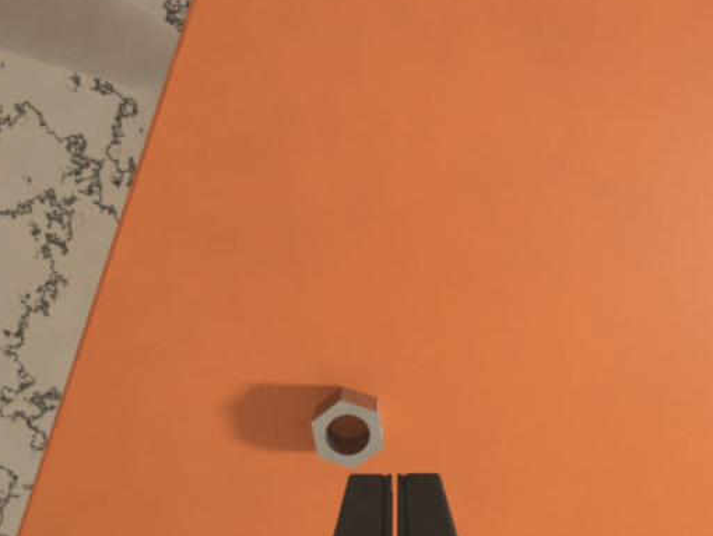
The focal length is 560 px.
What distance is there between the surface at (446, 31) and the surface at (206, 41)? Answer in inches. 2.5in.
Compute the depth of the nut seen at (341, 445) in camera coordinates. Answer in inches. 6.5in.
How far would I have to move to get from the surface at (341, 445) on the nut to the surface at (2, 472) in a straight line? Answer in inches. 43.2in.
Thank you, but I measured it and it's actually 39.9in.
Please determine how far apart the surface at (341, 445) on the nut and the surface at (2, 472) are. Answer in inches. 39.9in.
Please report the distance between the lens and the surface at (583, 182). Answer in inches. 5.6in.
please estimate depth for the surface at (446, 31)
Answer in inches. 5.4in.
